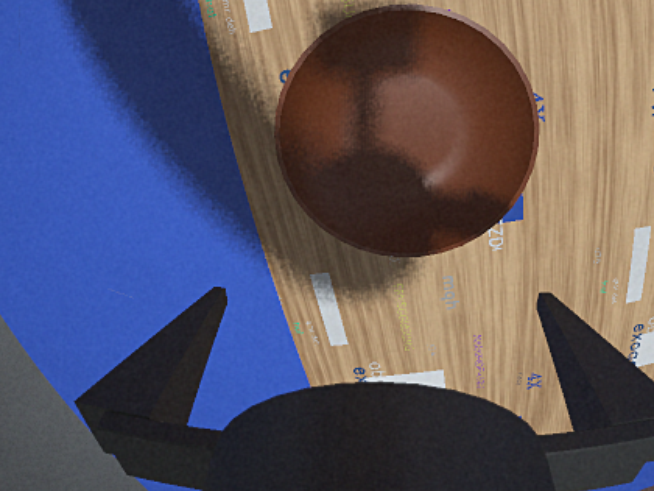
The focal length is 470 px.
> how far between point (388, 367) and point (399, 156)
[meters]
roughly 0.184 m
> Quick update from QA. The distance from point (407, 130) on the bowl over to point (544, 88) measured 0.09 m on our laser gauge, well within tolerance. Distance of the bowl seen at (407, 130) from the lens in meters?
roughly 0.279 m
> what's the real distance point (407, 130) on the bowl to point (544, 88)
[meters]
0.09 m
